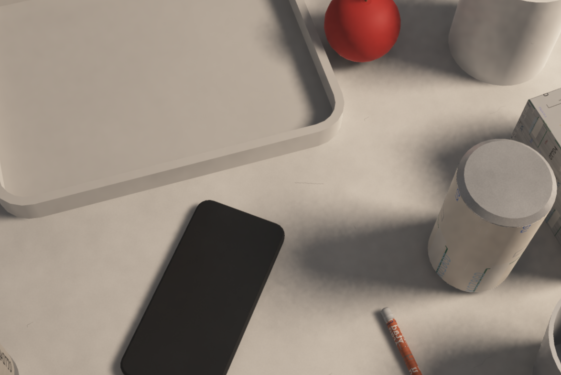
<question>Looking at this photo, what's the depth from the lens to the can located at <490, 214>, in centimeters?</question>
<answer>56.7 cm.</answer>
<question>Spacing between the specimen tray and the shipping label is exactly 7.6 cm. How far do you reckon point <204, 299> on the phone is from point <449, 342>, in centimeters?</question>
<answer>approx 18.4 cm</answer>
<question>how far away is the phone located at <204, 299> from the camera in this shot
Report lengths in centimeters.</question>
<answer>I'd say 65.6 cm.</answer>
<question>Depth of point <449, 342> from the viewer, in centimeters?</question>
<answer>65.3 cm.</answer>
